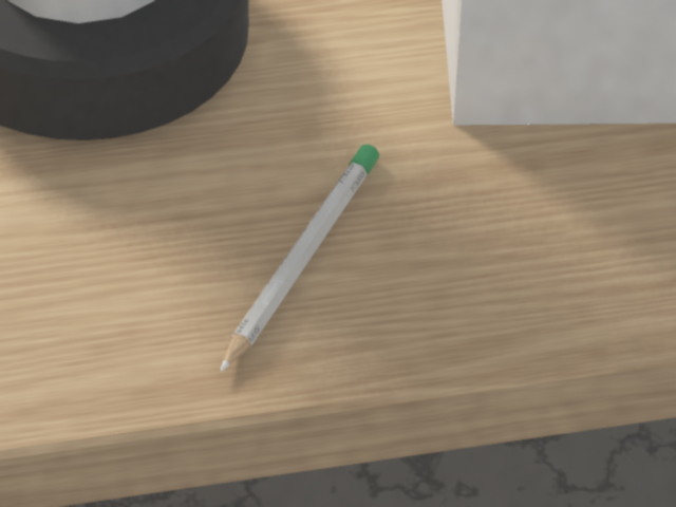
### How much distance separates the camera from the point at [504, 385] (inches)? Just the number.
30.5

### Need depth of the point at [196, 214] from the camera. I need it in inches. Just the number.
32.3

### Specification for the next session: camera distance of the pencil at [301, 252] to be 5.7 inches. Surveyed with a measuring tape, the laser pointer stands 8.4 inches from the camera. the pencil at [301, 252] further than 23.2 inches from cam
Yes.

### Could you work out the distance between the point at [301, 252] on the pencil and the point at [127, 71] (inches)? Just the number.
3.3

